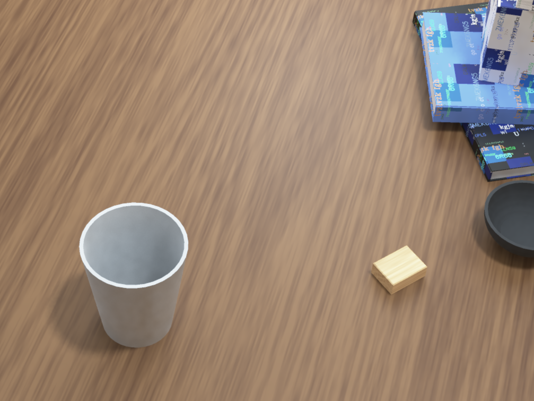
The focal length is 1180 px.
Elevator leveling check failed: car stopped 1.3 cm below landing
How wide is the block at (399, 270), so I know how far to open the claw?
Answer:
Approximately 4.1 cm
